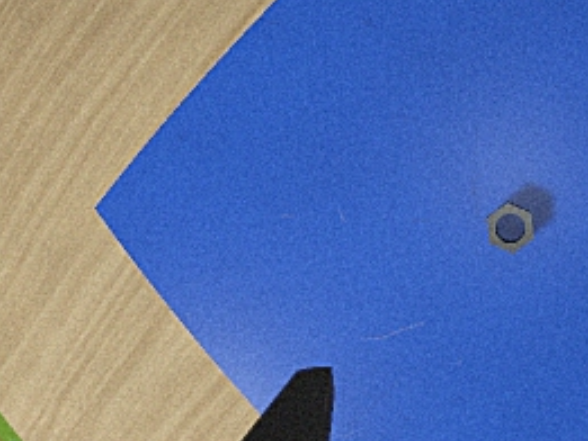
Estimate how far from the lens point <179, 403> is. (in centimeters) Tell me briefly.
Roughly 33.3 cm from the viewpoint.
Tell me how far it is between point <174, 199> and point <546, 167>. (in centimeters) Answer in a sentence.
They're about 18.5 cm apart.
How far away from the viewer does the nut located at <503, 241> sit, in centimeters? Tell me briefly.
About 25.1 cm from the camera.
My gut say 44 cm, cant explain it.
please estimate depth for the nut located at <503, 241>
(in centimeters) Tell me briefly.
About 25.1 cm.
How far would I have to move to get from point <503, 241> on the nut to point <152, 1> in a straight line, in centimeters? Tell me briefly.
Roughly 22.2 cm in a straight line.
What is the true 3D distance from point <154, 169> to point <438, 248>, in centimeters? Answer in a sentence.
I'd say 15.3 cm.
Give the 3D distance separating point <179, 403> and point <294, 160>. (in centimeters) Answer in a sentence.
I'd say 15.2 cm.
